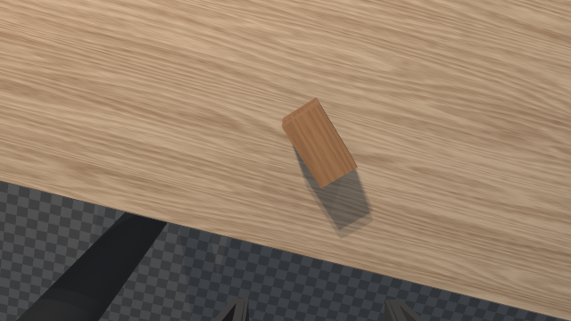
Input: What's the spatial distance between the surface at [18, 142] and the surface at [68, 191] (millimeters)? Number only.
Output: 54
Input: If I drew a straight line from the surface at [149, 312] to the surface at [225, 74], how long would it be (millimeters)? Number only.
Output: 1367
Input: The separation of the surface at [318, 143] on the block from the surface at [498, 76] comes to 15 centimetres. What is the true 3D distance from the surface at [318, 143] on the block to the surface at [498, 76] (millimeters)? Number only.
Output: 150
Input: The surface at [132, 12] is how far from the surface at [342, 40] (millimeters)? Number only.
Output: 157
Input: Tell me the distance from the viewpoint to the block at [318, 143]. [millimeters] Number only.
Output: 291
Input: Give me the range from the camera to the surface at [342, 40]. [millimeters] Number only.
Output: 309
